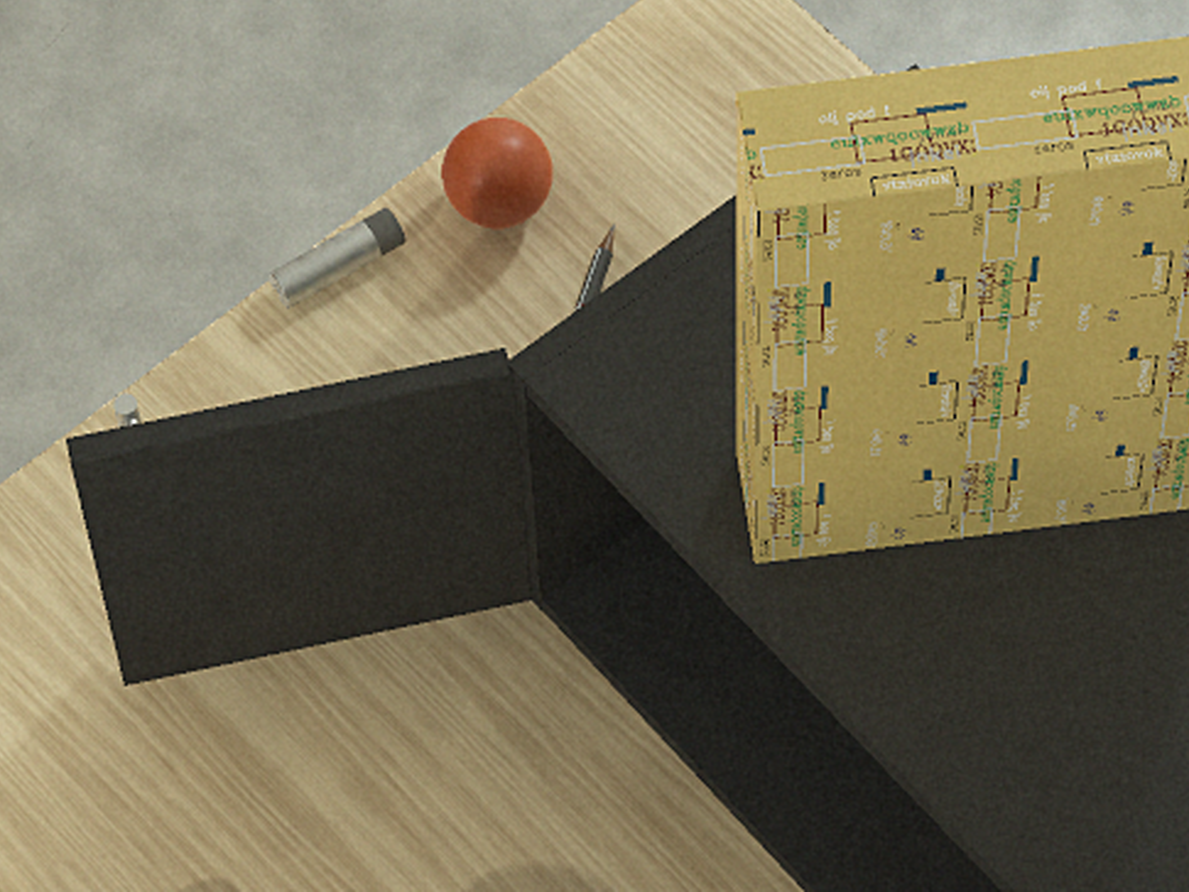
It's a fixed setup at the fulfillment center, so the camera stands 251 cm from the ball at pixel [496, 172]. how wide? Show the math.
Distance from the camera ≈ 251.0 cm (your figure)
Endpoints: (442, 172), (550, 172)
Size in the image = 550 - 442 = 108 px
Focal length ≈ 4970 px
True size = distance from the camera · size in the image / focal length = 251.0 · 108 / 4970 = 5.5 cm
